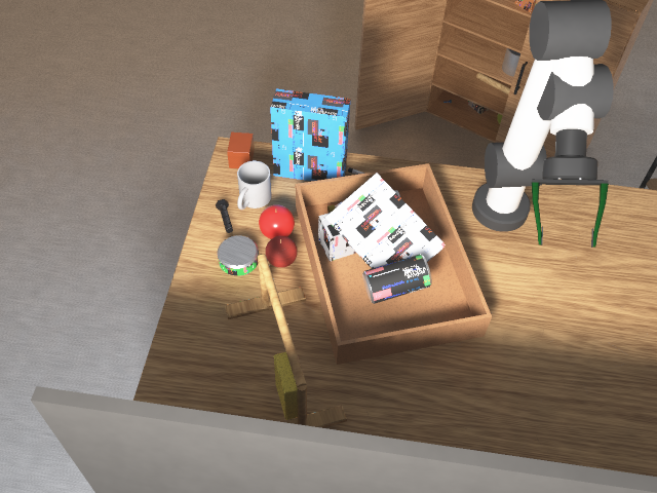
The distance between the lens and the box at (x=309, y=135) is 1572 mm.
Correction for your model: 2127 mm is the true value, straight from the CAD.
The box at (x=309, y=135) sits 2127 mm from the camera.
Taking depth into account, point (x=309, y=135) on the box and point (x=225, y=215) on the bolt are 339 mm apart.
